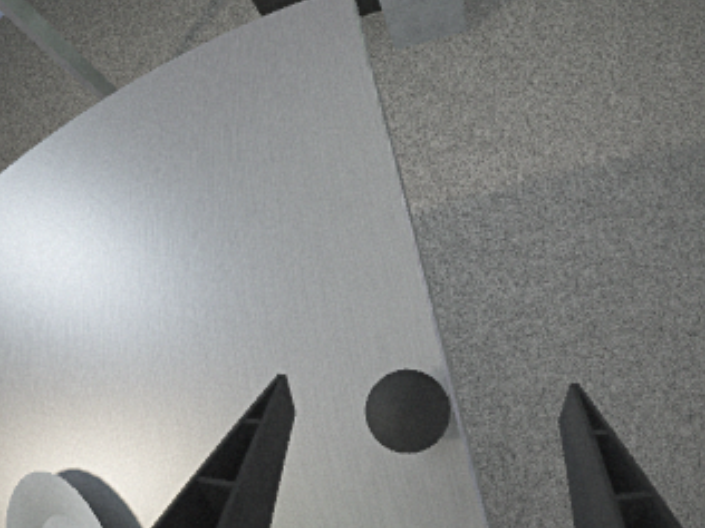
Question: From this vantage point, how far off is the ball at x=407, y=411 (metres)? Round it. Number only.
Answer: 0.19

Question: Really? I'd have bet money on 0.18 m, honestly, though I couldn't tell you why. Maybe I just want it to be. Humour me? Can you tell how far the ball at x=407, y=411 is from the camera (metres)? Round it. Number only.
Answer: 0.19

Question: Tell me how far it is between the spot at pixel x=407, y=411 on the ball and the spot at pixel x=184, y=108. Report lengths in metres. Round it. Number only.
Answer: 0.3

